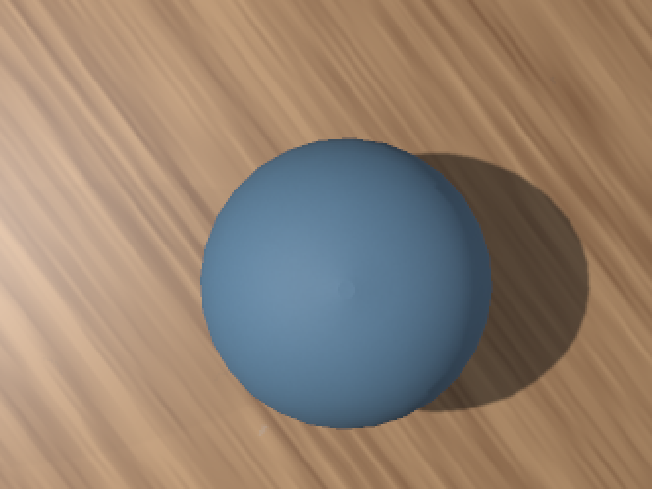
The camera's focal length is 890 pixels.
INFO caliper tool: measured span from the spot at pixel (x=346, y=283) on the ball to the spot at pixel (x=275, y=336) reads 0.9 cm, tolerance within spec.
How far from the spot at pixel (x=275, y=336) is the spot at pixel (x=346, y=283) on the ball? Straight line: 0.9 cm.
